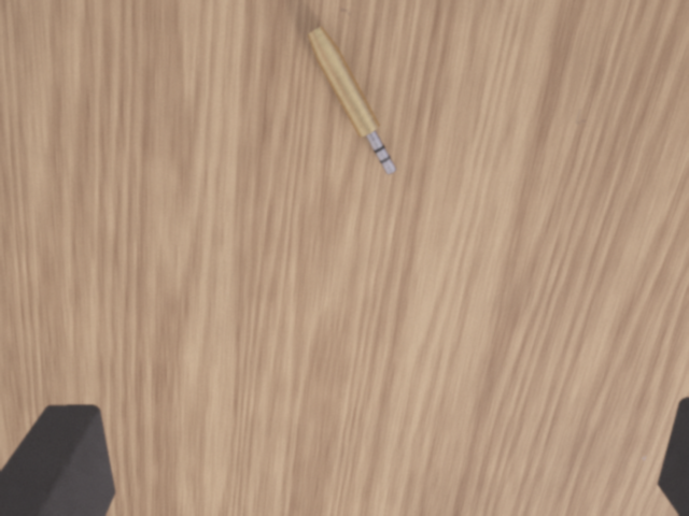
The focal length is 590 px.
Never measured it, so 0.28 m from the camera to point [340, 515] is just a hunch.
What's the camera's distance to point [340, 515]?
0.228 m
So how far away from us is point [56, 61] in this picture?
0.166 m
